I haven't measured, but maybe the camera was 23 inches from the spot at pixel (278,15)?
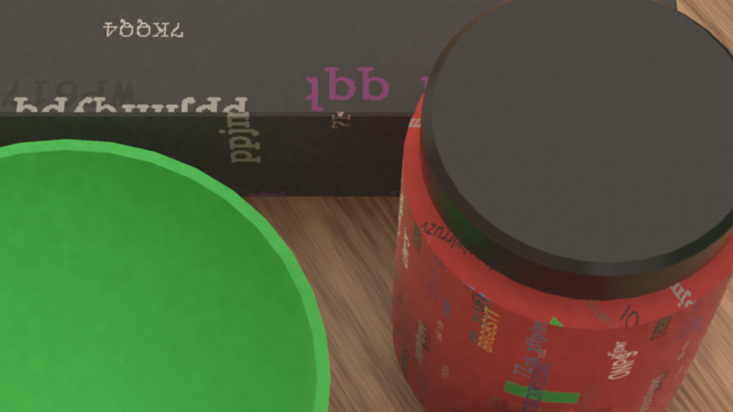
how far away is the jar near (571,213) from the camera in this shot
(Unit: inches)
Roughly 12.7 inches.
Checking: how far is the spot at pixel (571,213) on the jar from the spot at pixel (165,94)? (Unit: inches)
Roughly 5.1 inches.
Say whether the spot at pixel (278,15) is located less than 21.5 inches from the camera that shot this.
Yes.
